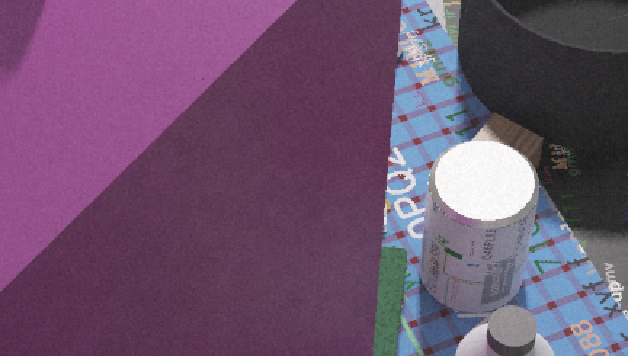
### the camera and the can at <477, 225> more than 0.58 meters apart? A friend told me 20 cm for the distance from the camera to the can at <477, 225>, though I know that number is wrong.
Yes

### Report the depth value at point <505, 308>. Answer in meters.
1.24 meters

